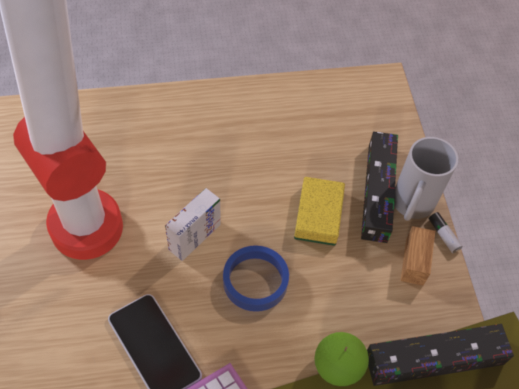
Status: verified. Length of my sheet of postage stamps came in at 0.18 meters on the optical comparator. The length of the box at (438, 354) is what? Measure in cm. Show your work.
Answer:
Distance ≈ 89.7 cm
Opposite edges: (368, 365), (508, 342)
Span in the image = √((508 - 368)² + (365 - 342)²) = 142 px
Focal length ≈ 670 px
Physical span = distance · span in the image / focal length = 89.7 · 142 / 670 = 19.0 cm
